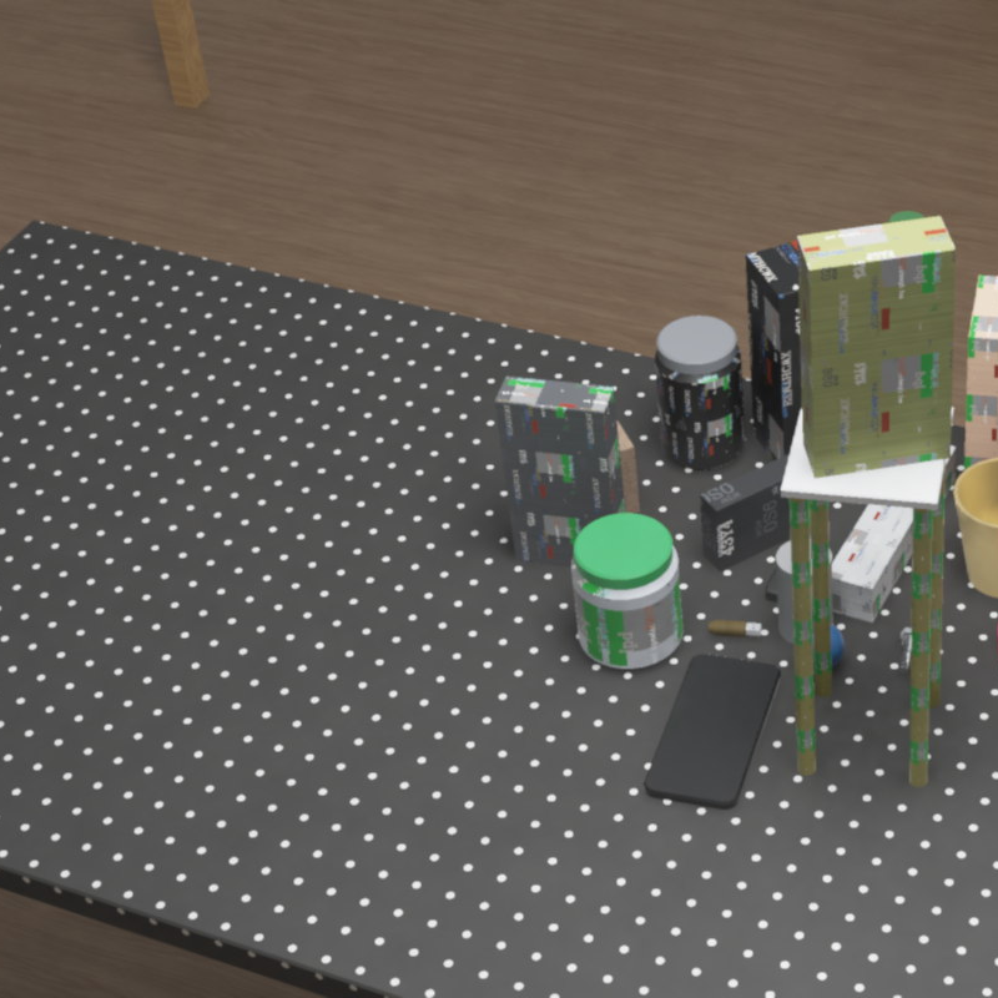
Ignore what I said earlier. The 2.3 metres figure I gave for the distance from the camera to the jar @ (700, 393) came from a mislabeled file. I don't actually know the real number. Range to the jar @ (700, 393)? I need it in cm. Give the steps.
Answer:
True size ≈ 13.5 cm
Endpoints: (696, 316), (703, 469)
Size in the image = √((703 - 696)² + (469 - 316)²) = 153 px
Focal length ≈ 2370 px
Depth = focal length × true size / size in the image = 2370 × 13.5 / 153 = 209.1 cm
